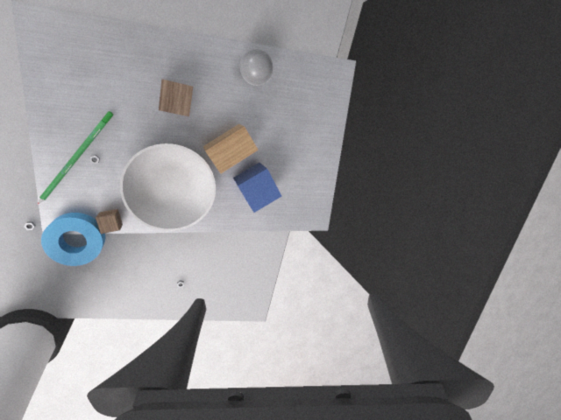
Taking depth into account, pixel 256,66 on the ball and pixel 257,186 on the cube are 15 centimetres apart.
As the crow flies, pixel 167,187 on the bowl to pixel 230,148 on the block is 11 centimetres.
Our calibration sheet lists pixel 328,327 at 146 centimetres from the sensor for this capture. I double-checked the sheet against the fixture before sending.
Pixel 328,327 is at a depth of 146 centimetres.
